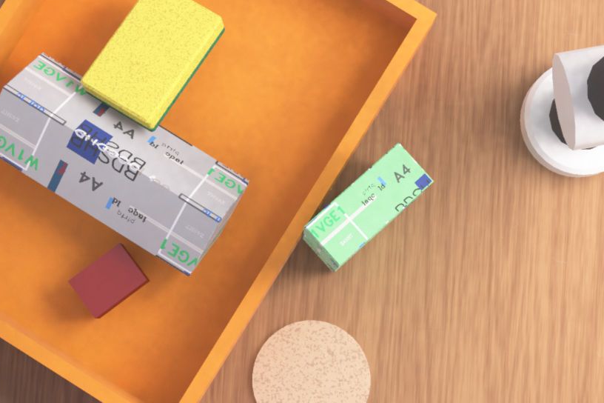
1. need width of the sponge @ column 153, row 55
7 cm.
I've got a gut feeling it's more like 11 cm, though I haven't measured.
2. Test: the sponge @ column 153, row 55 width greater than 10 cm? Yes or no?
No.
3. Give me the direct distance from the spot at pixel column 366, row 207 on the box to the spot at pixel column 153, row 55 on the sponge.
24 cm.
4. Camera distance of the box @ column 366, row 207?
127 cm.
